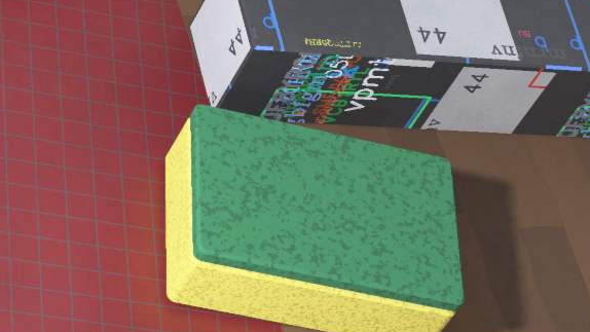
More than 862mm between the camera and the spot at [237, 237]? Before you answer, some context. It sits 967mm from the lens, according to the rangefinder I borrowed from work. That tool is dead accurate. Yes.
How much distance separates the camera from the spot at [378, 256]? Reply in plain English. The spot at [378, 256] sits 989mm from the camera.
